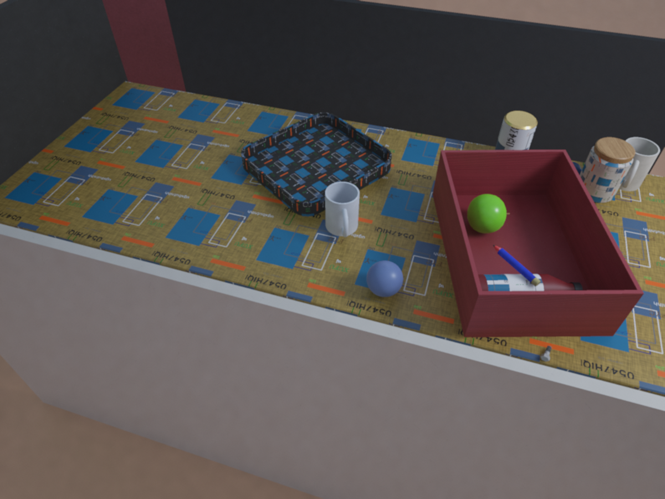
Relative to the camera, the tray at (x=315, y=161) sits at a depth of 121.8 cm.
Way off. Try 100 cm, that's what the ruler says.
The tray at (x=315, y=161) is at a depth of 100 cm.
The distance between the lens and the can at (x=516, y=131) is 93.3 cm.
